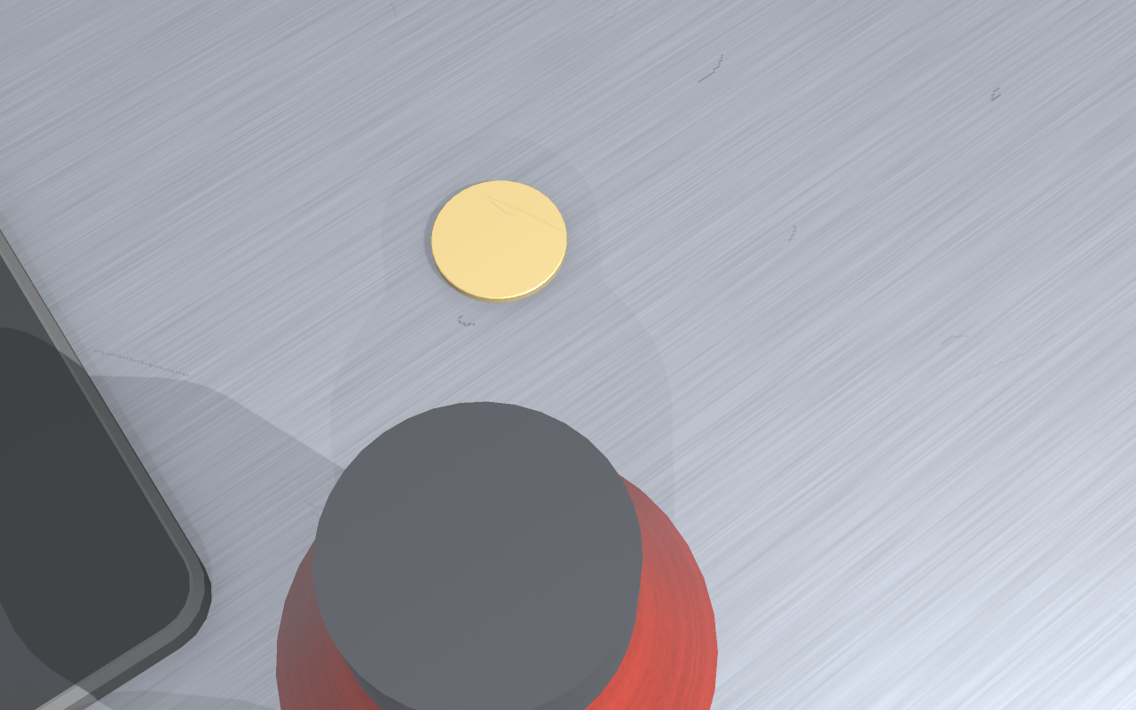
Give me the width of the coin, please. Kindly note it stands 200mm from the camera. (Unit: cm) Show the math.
Distance = 20.0 cm, as given
Edge pixels: (430, 241), (566, 241)
Size in pixels = 566 − 430 = 136 px
Focal length ≈ 1460 px
Actual size = distance × size in pixels / focal length = 20.0 × 136 / 1460 = 1.9 cm
